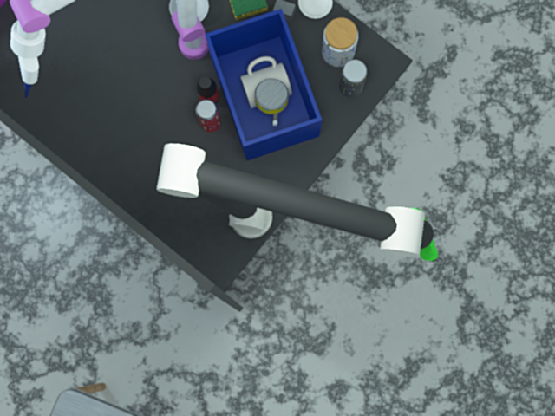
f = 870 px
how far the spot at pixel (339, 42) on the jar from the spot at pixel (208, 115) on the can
0.37 meters
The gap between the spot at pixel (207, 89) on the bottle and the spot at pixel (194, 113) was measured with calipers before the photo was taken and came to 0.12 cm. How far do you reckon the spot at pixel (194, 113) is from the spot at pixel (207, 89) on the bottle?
That 0.12 cm doesn't fit this picture. I'd estimate 0.12 meters.
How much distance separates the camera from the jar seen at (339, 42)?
2.15 meters
